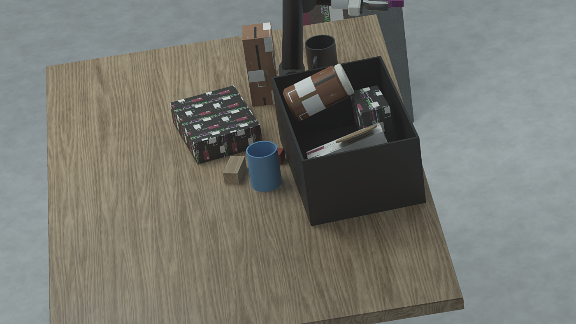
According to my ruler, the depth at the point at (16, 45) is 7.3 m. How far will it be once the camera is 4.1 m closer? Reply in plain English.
That comes to 3.2 m.
